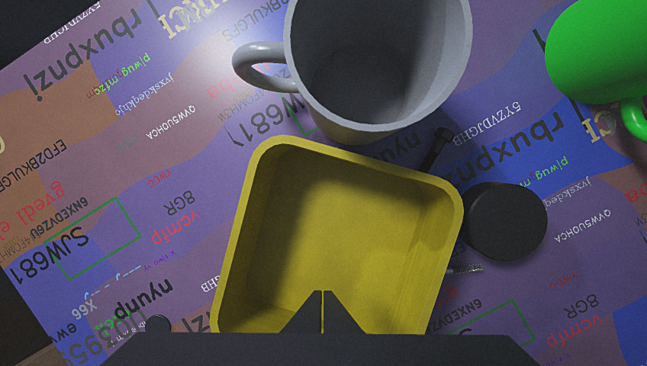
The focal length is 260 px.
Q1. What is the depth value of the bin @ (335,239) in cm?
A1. 21.7 centimeters.

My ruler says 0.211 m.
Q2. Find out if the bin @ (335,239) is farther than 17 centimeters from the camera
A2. Yes.

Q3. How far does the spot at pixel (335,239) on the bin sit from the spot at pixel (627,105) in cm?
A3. 22.1 centimeters.

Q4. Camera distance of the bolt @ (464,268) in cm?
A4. 20.5 centimeters.

